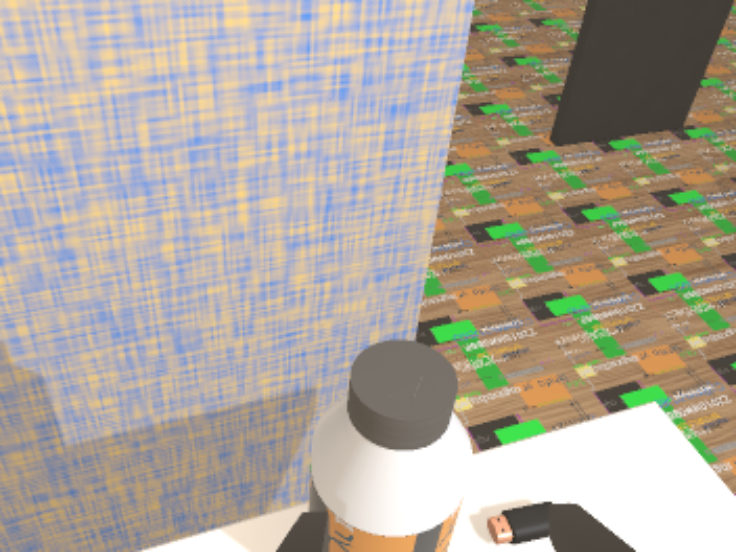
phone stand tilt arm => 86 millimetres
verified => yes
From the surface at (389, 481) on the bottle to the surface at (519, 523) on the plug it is 96 millimetres.
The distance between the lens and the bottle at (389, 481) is 206 millimetres.
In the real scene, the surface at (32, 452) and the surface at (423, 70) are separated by 393 millimetres, point to point.
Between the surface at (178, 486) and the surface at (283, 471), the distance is 97 millimetres.
